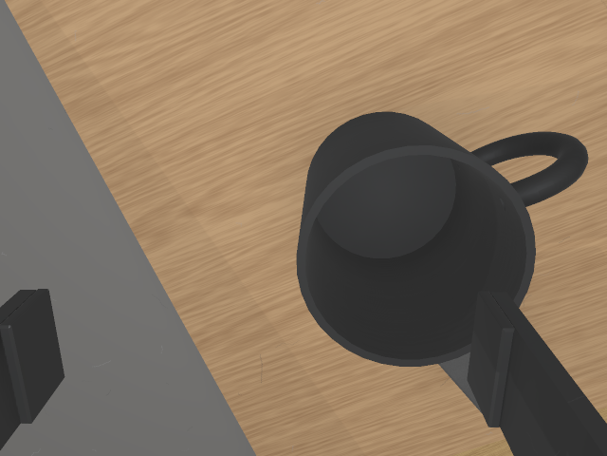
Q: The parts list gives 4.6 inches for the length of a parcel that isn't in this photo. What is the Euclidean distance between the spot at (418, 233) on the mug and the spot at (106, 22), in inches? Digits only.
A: 7.4
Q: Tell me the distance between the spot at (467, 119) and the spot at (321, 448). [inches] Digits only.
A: 8.4
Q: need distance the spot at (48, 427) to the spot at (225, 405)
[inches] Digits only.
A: 4.5
